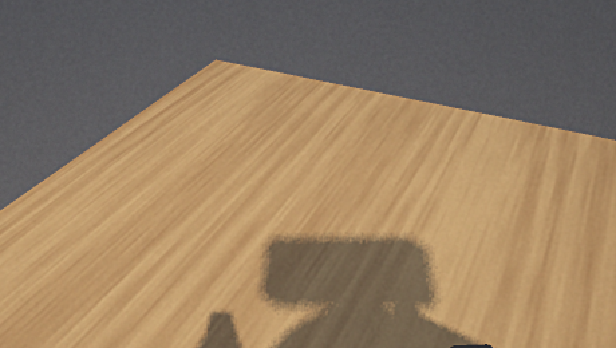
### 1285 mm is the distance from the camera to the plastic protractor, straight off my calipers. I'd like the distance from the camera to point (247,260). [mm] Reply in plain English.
263 mm.

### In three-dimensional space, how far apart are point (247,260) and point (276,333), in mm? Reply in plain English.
approx 46 mm

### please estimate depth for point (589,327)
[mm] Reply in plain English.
Its depth is about 240 mm.

